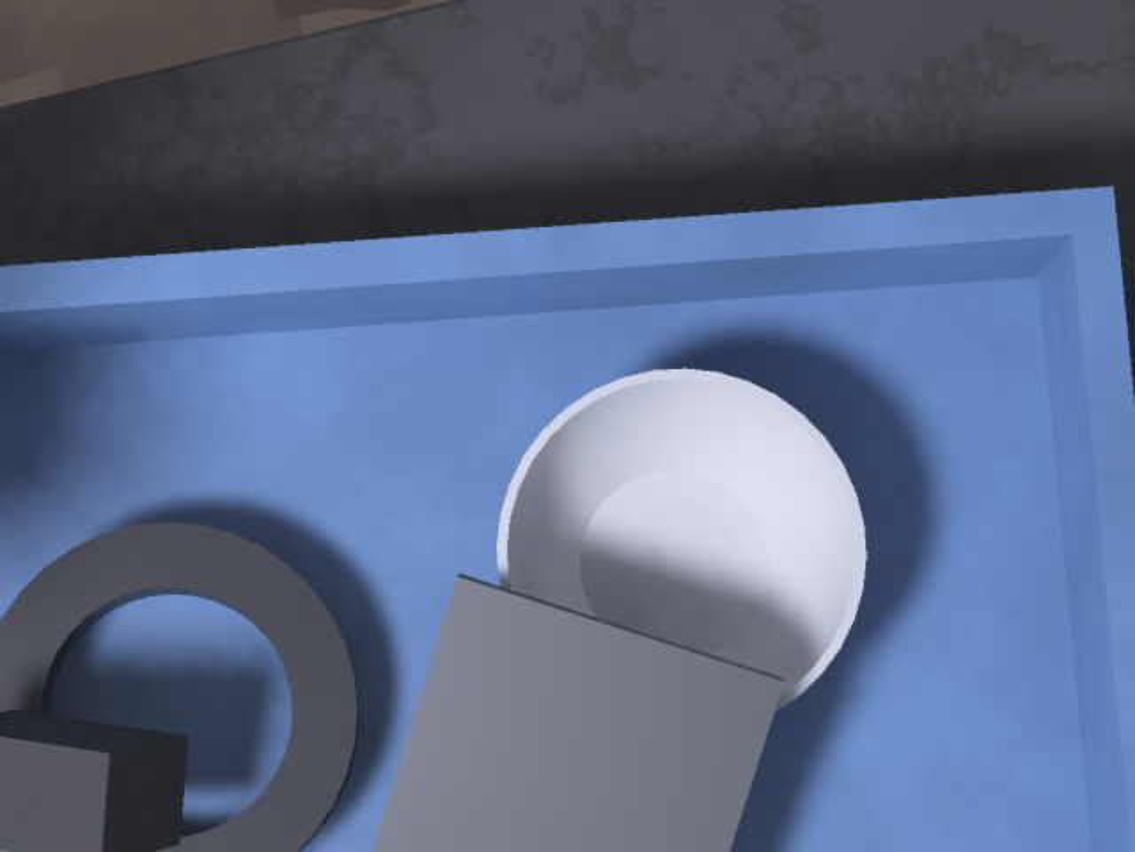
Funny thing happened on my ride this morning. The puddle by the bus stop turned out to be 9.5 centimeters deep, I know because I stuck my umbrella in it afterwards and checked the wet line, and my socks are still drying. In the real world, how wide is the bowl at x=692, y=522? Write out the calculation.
Distance from the camera ≈ 118.7 cm
Opposite edges: (534, 442), (860, 591)
Size in the image = √((860 − 534)² + (591 − 442)²) = 358 px
Focal length ≈ 3950 px
Physical size = distance from the camera × size in the image / focal length = 118.7 × 358 / 3950 = 10.8 cm
